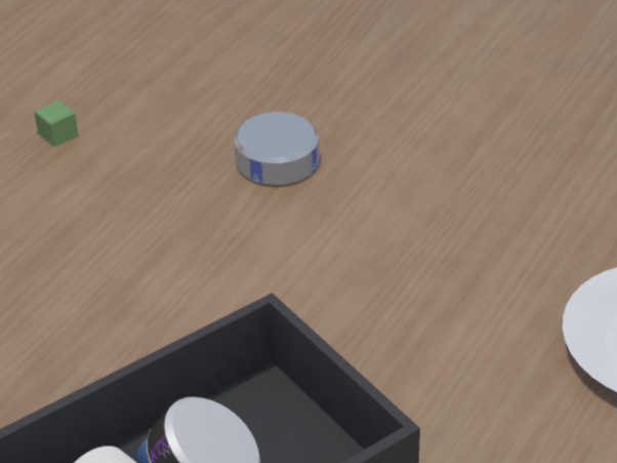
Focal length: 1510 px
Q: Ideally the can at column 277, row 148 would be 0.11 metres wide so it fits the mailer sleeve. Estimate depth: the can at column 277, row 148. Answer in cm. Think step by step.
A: True size ≈ 8.3 cm
Edges: (235, 148), (318, 148)
Apparent size = 318 − 235 = 83 px
Distance = focal length × true size / apparent size = 1510 × 8.3 / 83 = 151.0 cm
